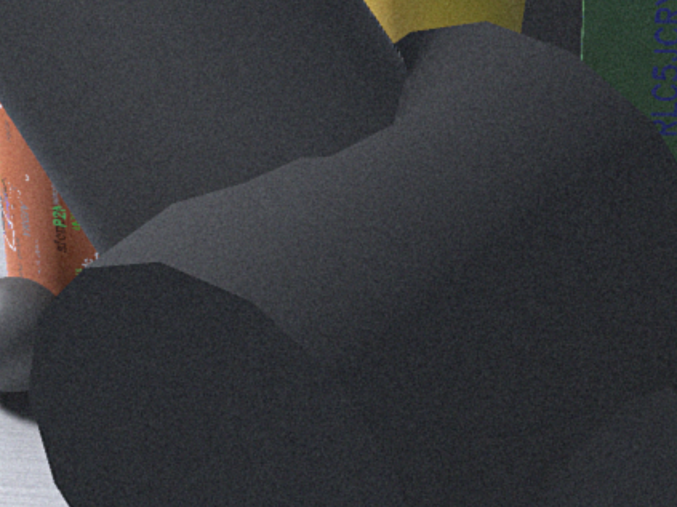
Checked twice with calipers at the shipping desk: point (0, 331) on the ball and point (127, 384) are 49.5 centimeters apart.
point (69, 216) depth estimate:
115.1 centimeters
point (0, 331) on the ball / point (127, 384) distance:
49.5 centimeters
